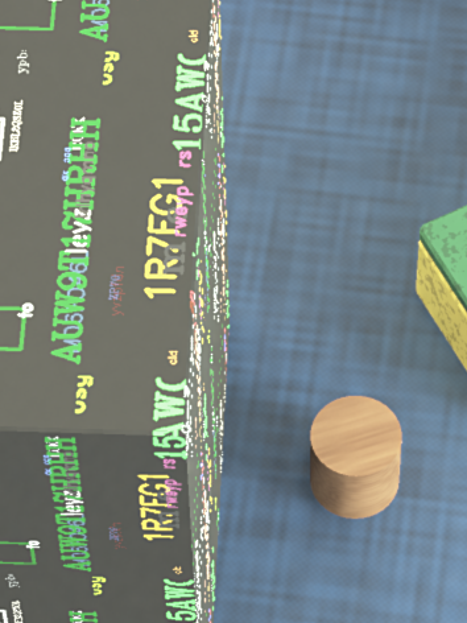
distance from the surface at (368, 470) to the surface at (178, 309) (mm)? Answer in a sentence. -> Going straight from the surface at (368, 470) to the surface at (178, 309) covers 191 mm.
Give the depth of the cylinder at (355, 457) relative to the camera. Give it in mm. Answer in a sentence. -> The range from the camera to the cylinder at (355, 457) is 918 mm.
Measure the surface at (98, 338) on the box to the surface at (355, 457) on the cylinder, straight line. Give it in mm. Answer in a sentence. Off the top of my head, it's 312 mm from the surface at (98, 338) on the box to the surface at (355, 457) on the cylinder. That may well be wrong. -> From the surface at (98, 338) on the box to the surface at (355, 457) on the cylinder it is 200 mm.
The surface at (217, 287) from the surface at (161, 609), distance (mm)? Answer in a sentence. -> A string stretched from the surface at (217, 287) to the surface at (161, 609) would measure 111 mm.
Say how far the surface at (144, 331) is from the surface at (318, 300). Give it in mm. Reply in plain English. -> Straight-line distance, the surface at (144, 331) to the surface at (318, 300): 249 mm.
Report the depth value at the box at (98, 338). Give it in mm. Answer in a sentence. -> The distance from the camera to the box at (98, 338) is 735 mm.
